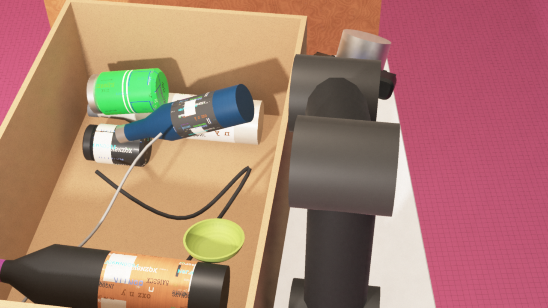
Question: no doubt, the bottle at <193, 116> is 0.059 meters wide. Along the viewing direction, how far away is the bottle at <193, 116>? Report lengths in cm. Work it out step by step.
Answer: Physical size = 5.9 cm (as stated)
Endpoints: (179, 99), (189, 137)
Size in the image = √((189 − 179)² + (137 − 99)²) = 39 px
Focal length ≈ 860 px
Distance from the camera = focal length × physical size ÷ size in the image = 860 × 5.9 ÷ 39 = 130.1 cm
